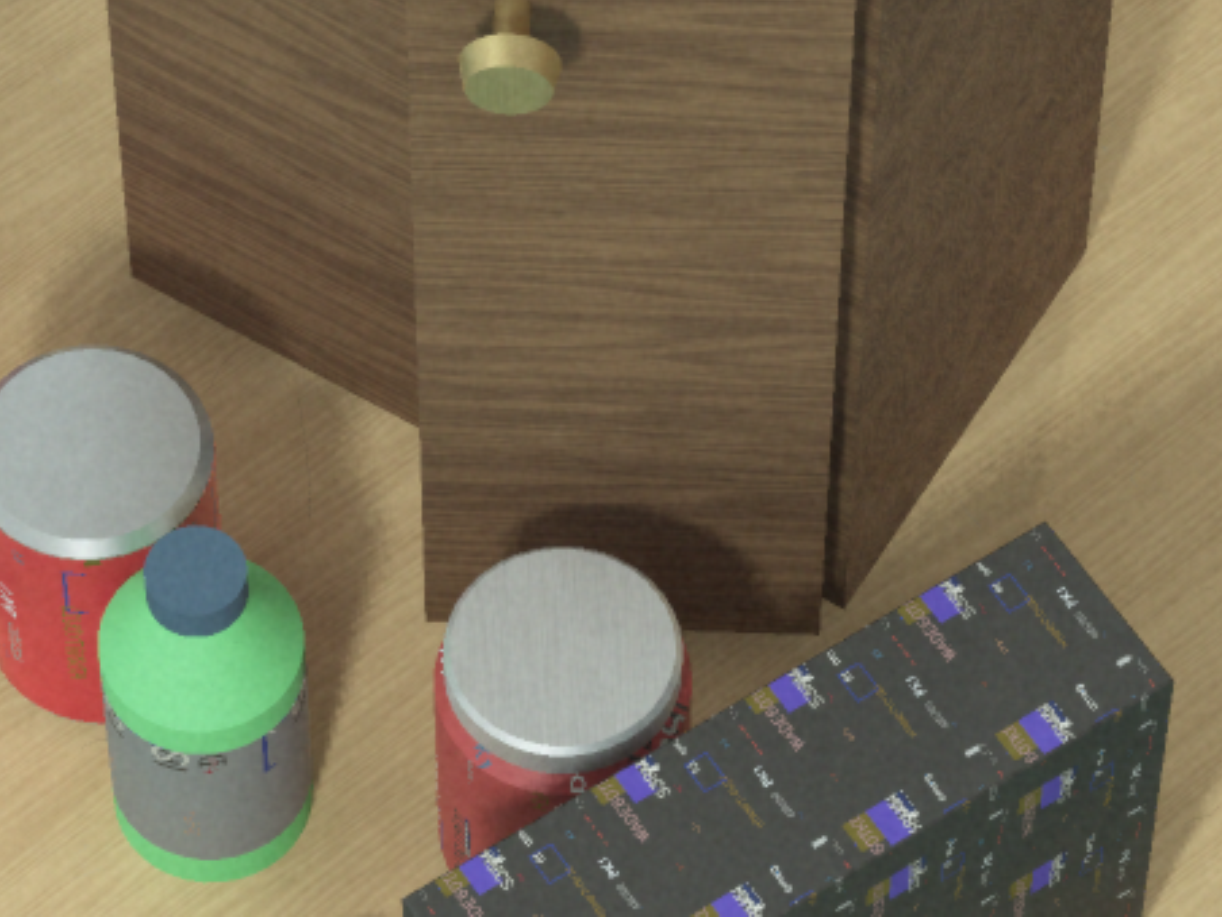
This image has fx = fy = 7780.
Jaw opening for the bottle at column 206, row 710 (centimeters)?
6cm
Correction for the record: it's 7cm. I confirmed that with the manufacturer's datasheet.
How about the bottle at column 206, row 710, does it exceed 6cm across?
yep
